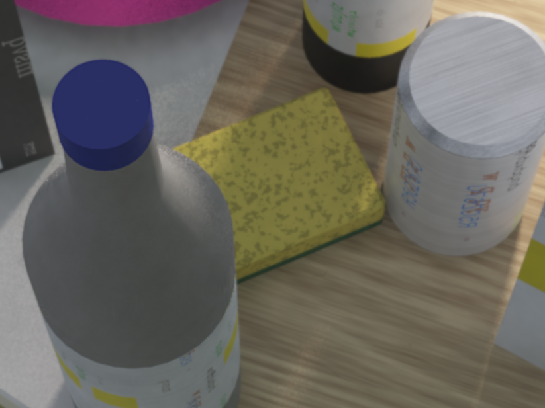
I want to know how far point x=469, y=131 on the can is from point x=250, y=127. Estimated: 140 mm.
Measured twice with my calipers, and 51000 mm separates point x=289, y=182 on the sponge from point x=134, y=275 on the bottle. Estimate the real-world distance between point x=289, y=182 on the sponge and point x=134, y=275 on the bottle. That 51000 mm doesn't fit this picture. I'd estimate 229 mm.
